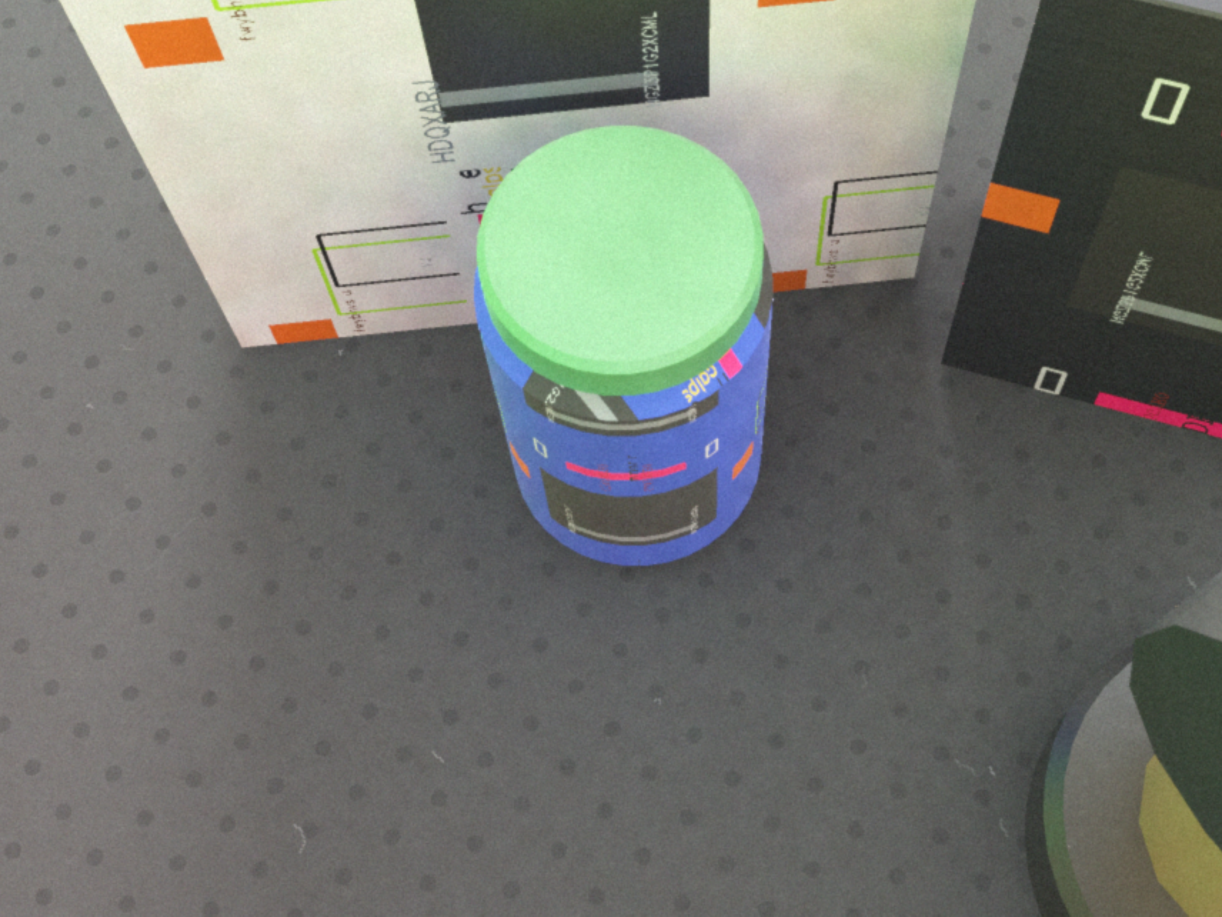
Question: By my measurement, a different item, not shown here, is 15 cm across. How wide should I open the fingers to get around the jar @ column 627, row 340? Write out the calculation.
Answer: Depth ≈ 39.9 cm
Endpoints: (484, 345), (768, 345)
Apparent span = 768 − 484 = 284 px
Focal length ≈ 1740 px
Actual span = depth × apparent span ÷ focal length = 39.9 × 284 ÷ 1740 = 6.5 cm
